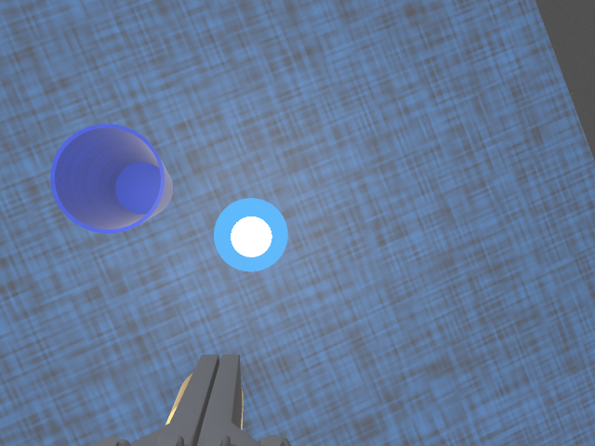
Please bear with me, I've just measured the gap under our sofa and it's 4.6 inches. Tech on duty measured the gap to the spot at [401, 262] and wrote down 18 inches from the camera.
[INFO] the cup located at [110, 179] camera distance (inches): 16
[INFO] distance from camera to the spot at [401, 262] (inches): 18
